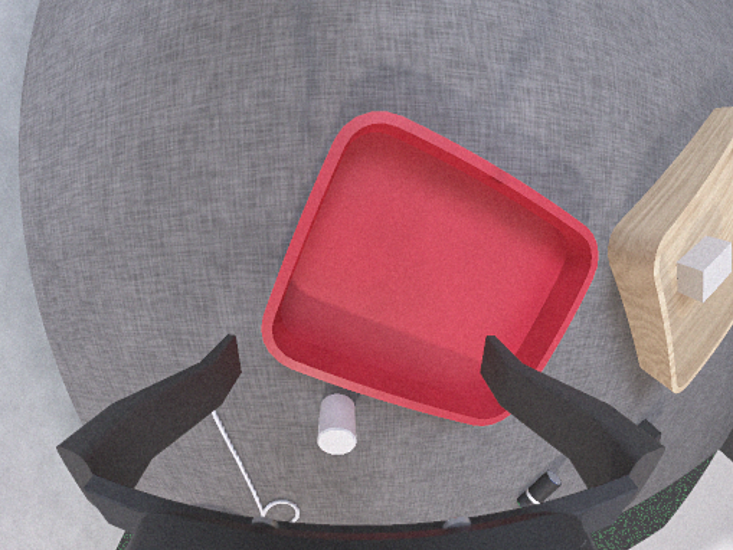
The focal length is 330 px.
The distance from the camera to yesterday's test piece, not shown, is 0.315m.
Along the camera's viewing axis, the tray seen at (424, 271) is 0.219m out.
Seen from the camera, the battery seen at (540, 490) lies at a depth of 0.276m.
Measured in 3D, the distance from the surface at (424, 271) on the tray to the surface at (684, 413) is 0.507m.
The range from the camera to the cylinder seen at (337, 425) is 0.207m.
